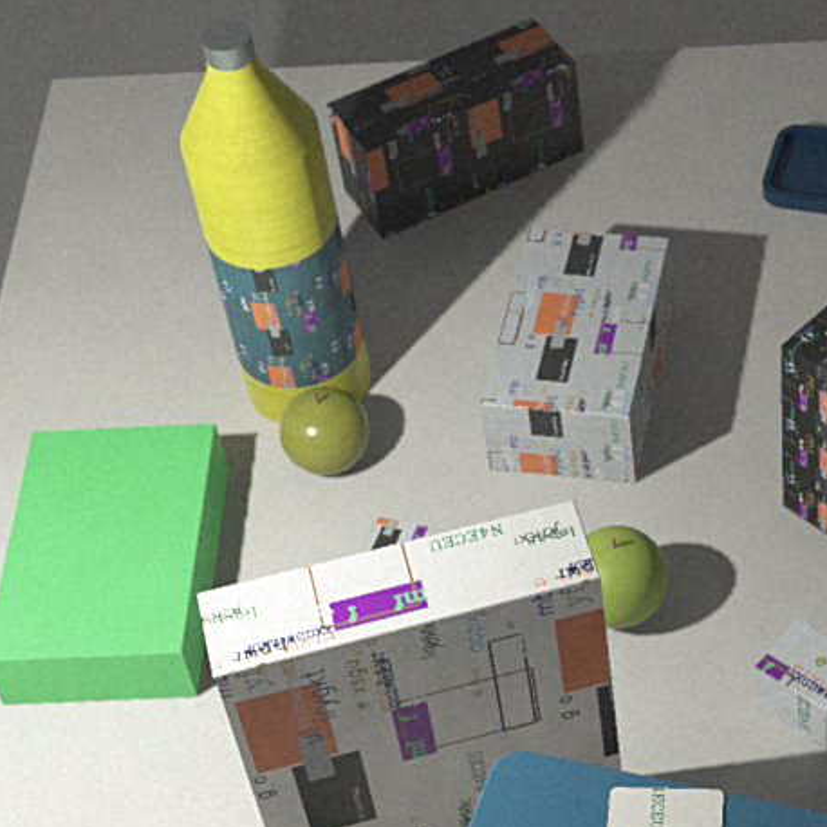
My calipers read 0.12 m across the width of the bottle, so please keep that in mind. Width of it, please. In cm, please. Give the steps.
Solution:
Actual size ≈ 12.0 cm (given)
There's nothing to calculate: the width is 12.0 cm.
